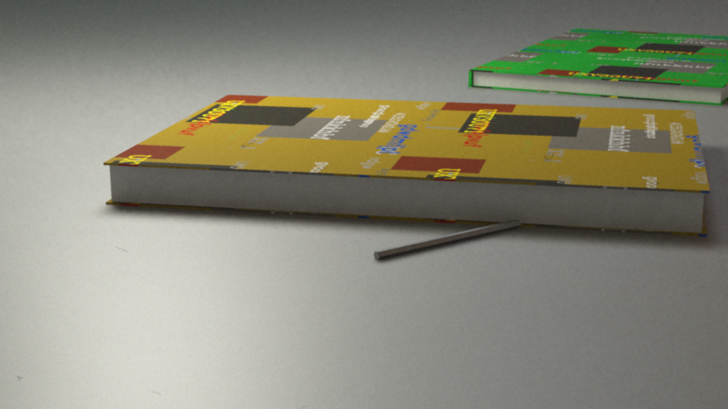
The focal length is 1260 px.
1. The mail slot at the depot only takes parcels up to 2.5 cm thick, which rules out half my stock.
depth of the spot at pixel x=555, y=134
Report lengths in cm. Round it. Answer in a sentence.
It's about 57 cm away.
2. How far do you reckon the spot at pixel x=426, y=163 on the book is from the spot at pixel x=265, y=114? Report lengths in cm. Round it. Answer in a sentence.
It comes to 13 cm.
